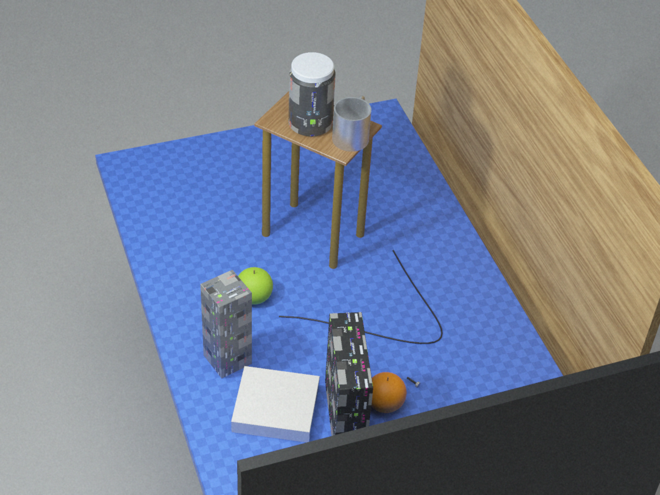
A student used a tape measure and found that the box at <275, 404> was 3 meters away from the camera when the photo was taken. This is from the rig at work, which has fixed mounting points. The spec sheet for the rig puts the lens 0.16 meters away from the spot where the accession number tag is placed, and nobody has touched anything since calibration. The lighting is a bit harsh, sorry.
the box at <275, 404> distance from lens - 3 meters
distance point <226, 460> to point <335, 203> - 0.72 meters
